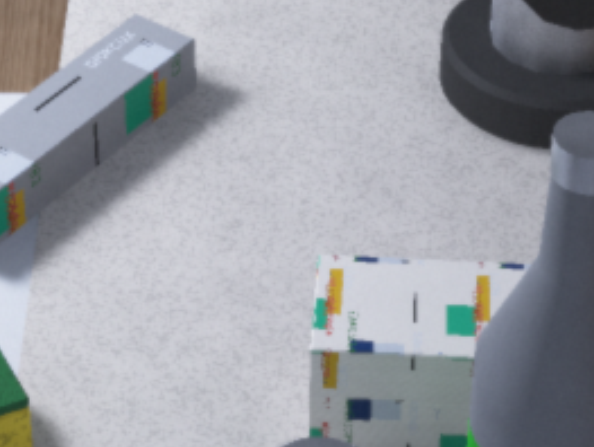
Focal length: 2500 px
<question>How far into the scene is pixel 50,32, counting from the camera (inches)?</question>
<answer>108.9 in</answer>
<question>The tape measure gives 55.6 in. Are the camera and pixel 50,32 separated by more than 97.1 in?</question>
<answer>nope</answer>
